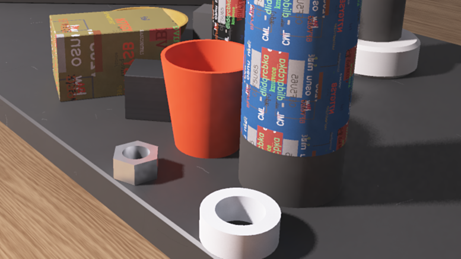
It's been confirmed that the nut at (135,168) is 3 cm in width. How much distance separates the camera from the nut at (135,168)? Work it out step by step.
Real span = 3.0 cm, as given
Endpoints: (113, 162), (157, 162)
Apparent span = 157 - 113 = 44 px
Focal length ≈ 600 px
Distance from the camera = focal length × real span / apparent span = 600 × 3.0 / 44 = 40.9 cm
